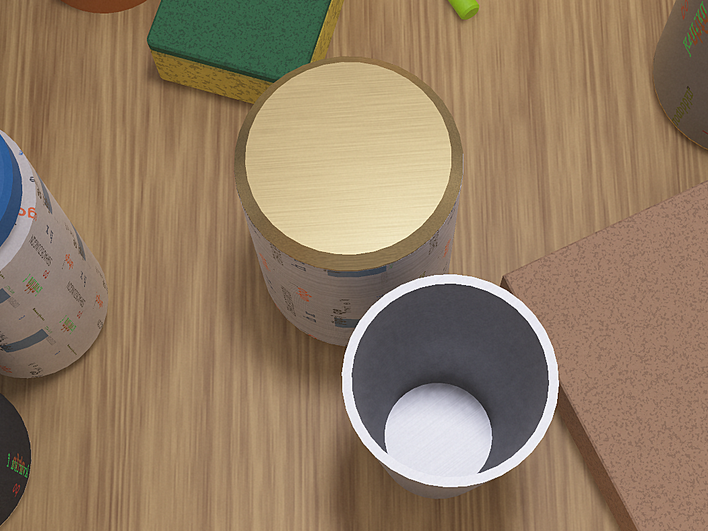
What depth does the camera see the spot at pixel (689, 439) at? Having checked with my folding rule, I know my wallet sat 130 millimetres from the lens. 486 millimetres
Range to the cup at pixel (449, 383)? 518 millimetres
